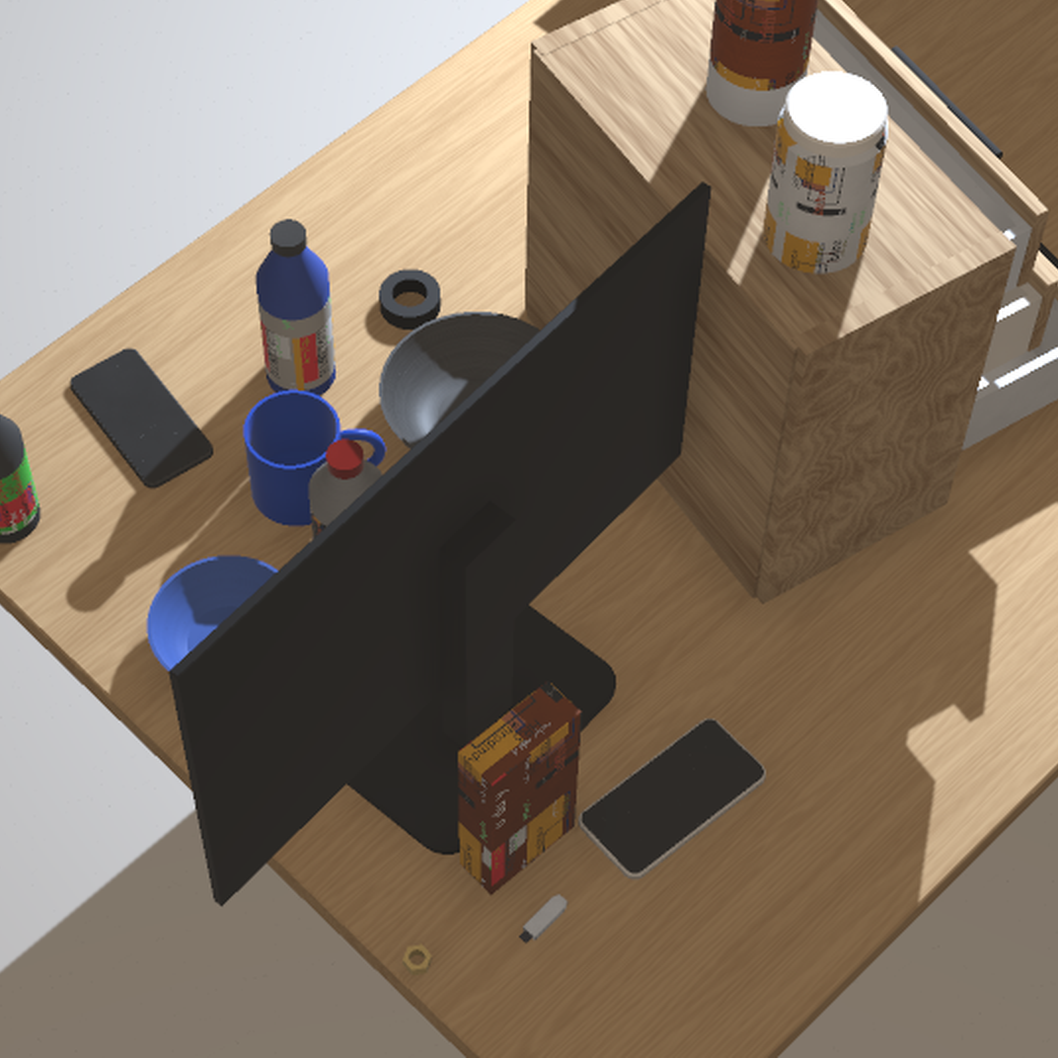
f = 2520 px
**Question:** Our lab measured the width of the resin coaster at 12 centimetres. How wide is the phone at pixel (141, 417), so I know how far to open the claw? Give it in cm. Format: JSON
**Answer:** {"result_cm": 7}

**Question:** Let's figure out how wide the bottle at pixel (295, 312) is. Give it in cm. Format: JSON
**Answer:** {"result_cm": 6}

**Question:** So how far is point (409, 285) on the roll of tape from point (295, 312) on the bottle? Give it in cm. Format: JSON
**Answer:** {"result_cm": 19}

